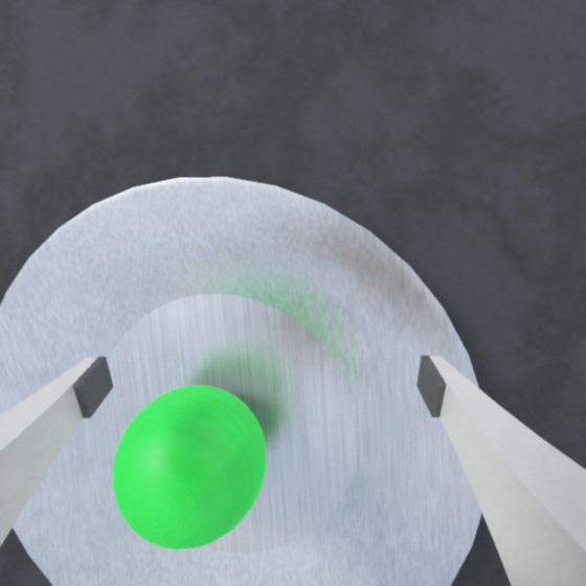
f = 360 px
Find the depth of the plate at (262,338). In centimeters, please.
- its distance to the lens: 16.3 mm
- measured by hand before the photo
That 16.3 mm doesn't fit this picture. I'd estimate 16.3 cm.
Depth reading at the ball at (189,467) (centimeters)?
About 11.7 cm
